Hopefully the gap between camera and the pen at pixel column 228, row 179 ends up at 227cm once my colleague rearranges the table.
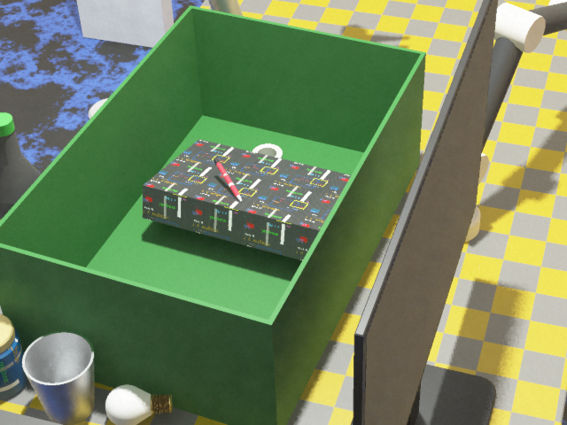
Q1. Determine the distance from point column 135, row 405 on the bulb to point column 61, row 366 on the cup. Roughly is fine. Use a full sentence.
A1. The direct distance between point column 135, row 405 on the bulb and point column 61, row 366 on the cup works out to 13cm.

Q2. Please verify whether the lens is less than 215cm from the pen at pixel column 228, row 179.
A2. Yes

